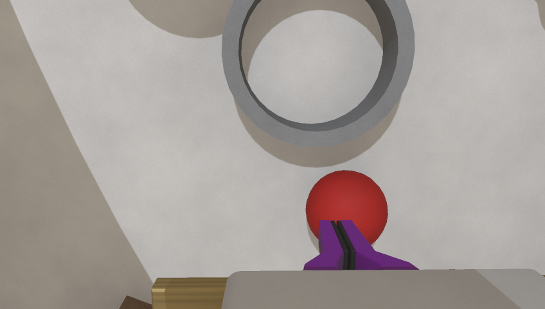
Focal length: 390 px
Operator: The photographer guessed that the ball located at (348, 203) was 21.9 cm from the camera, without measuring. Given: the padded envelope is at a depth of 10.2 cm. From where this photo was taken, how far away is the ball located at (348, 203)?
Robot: approx. 18.5 cm
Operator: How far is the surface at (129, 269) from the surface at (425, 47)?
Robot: approx. 21.3 cm
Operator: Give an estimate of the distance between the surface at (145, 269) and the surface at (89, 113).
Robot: approx. 9.8 cm
